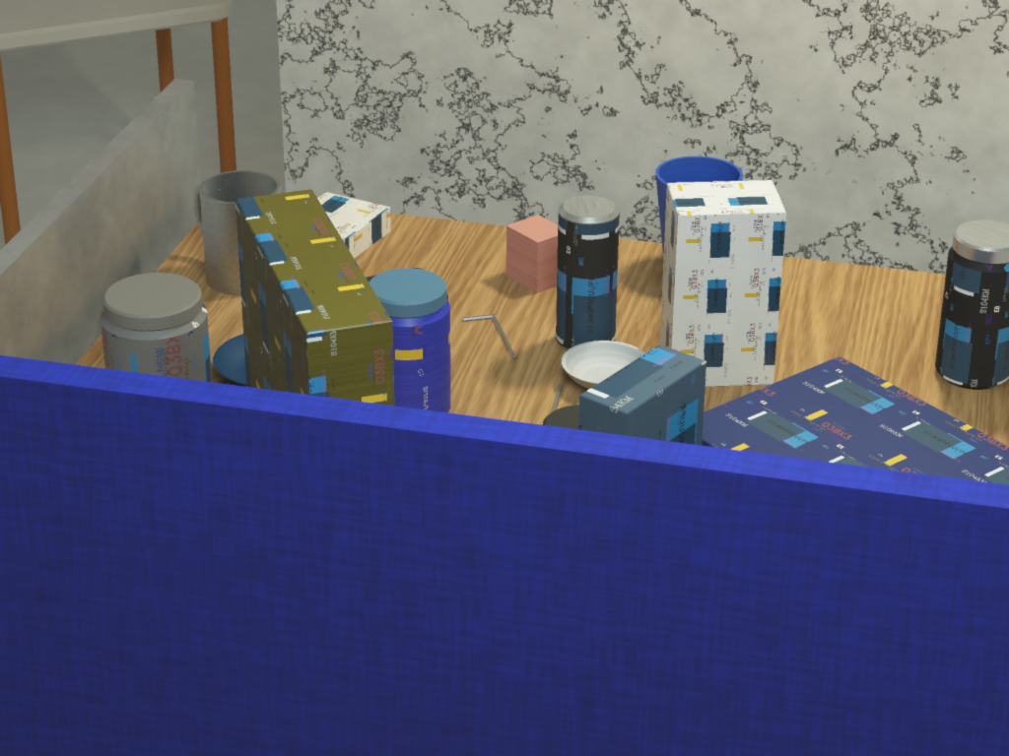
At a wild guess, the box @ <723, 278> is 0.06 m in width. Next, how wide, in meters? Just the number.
0.1
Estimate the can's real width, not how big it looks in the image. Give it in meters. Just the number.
0.05
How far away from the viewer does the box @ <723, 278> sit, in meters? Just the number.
1.83
